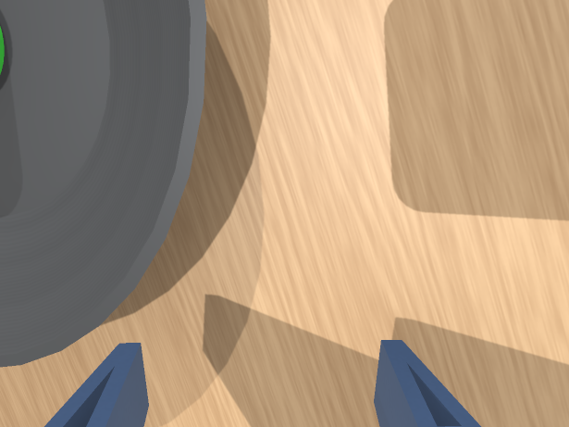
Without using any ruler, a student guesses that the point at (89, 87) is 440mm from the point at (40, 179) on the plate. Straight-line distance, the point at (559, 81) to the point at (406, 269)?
around 46mm

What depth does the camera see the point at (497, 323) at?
around 102mm

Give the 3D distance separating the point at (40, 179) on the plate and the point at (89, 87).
around 29mm

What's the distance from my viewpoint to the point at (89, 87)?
around 114mm

